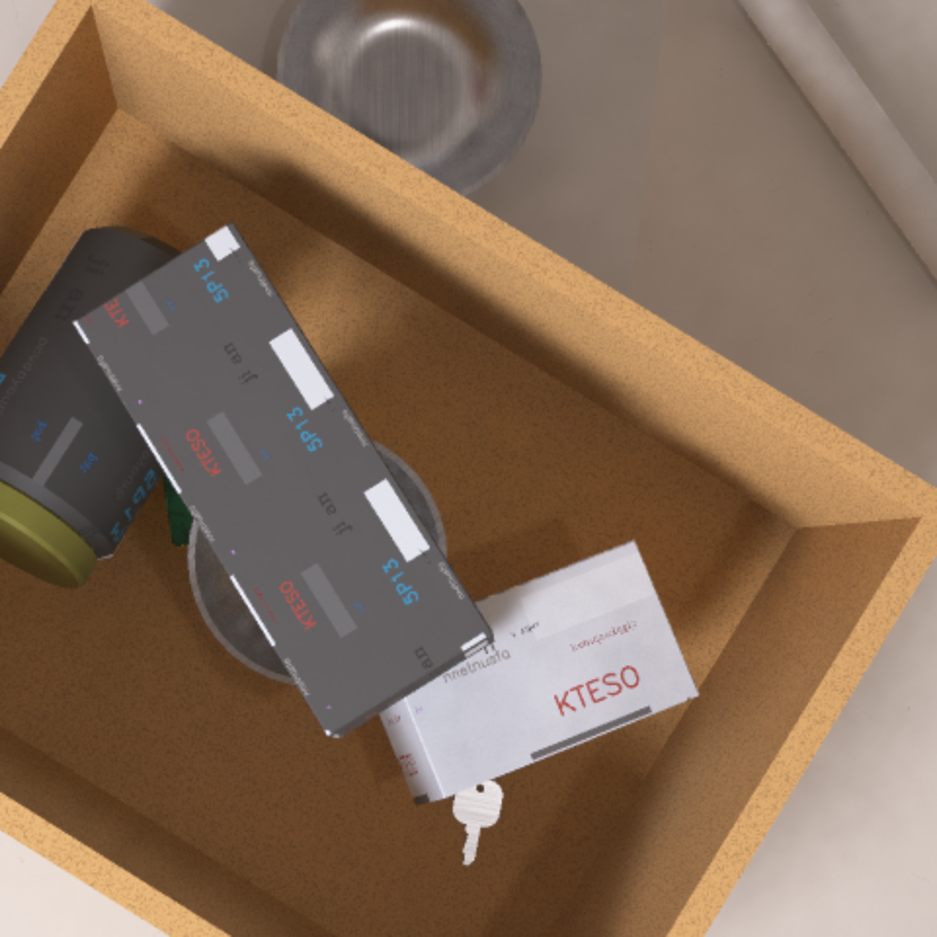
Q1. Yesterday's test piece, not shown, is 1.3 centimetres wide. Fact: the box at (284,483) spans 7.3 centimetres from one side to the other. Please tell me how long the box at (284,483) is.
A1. 19.4 centimetres

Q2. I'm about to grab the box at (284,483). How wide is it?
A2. 7.3 centimetres

